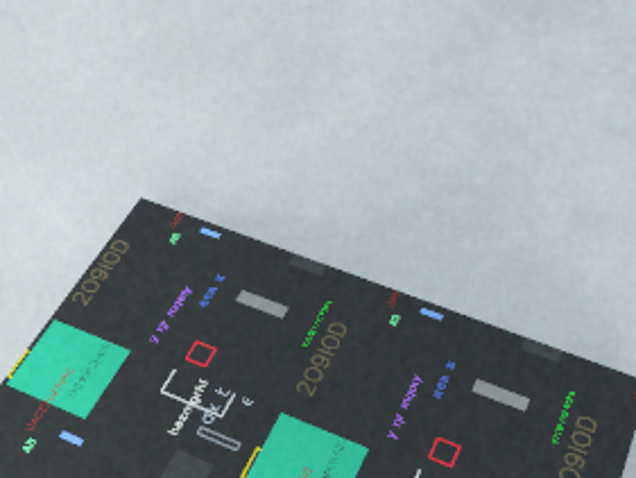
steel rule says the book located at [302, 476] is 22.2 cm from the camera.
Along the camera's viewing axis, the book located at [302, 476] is 22.2 cm out.
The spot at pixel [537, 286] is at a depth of 27.7 cm.
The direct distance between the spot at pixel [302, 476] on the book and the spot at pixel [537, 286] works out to 10.6 cm.
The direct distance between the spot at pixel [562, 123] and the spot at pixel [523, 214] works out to 4.7 cm.
